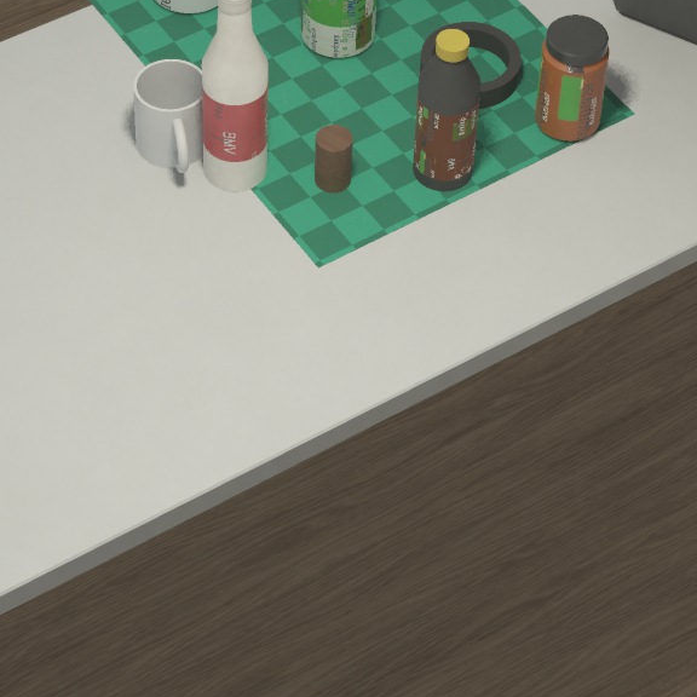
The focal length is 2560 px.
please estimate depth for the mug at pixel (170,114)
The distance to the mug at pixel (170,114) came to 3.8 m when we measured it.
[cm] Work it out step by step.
Distance from the camera = 380.0 cm (your figure)
Answer: 380.0 cm
